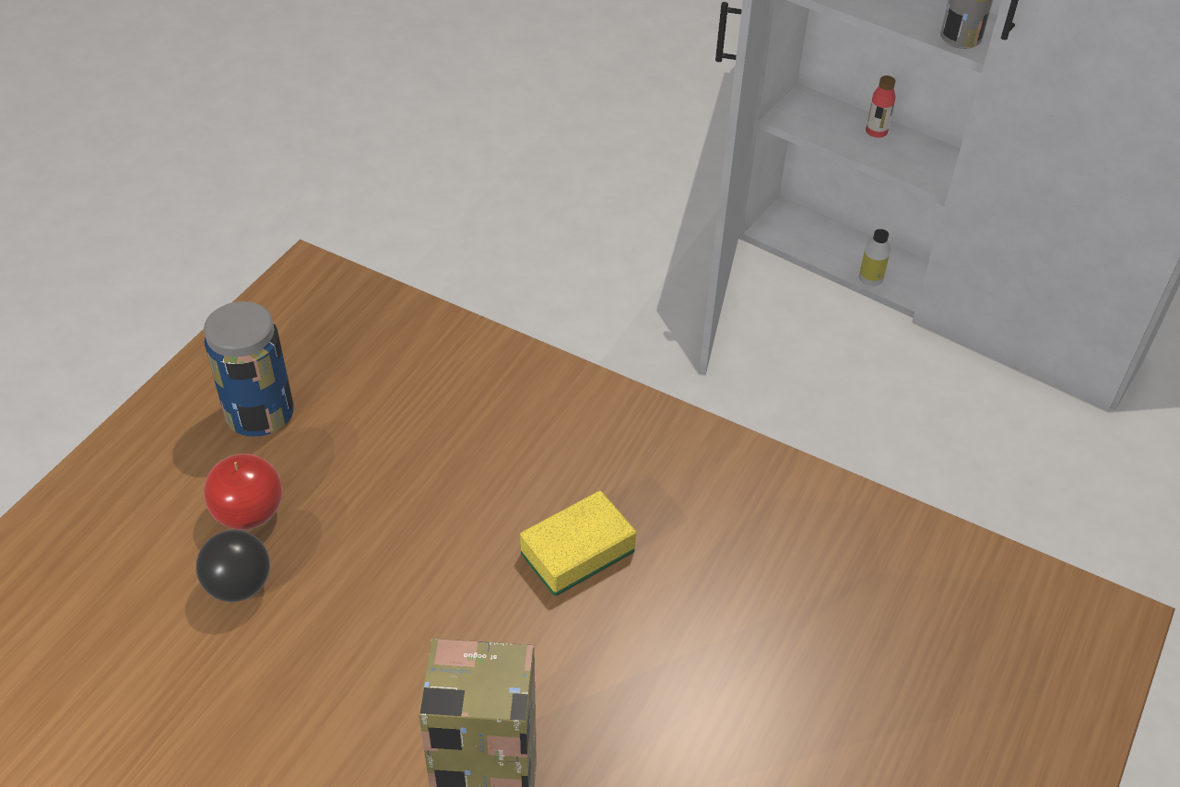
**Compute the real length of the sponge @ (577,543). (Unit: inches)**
About 4 inches.

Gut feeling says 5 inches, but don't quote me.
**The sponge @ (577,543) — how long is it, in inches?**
About 4 inches.

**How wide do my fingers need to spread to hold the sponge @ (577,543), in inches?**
About 2.7 inches.

